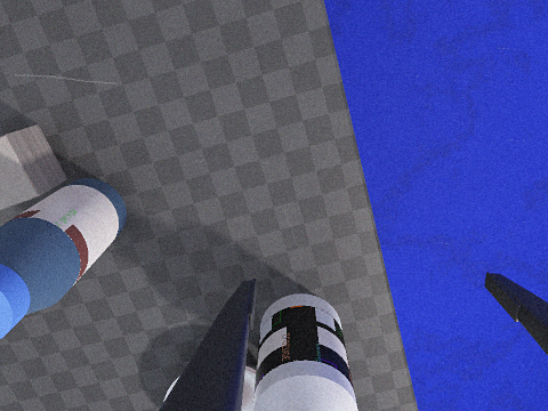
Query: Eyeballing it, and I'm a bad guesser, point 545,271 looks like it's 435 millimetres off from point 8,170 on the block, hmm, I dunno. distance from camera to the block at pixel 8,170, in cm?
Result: 25 centimeters.
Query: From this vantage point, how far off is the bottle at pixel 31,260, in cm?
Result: 20.1 centimeters.
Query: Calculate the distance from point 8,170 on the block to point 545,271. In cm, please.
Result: 141.2 centimeters.
